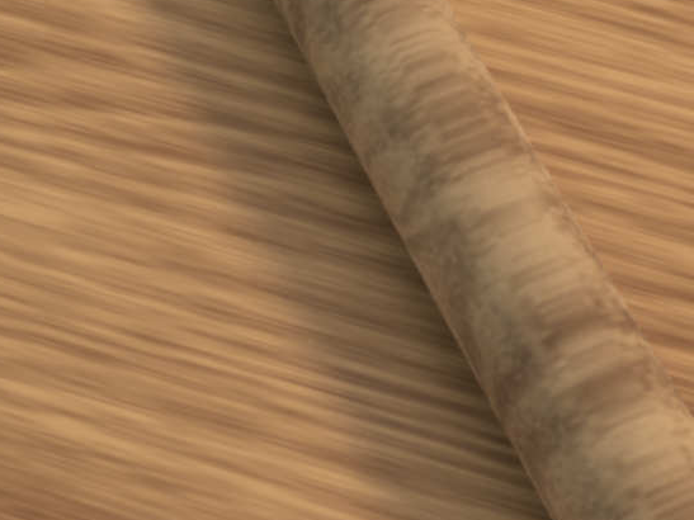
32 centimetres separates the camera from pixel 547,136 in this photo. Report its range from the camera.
32 centimetres from the camera.
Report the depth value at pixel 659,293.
30.8 centimetres.
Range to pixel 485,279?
It's 27.7 centimetres away.
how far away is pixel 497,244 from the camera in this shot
The camera is 27.7 centimetres from pixel 497,244.
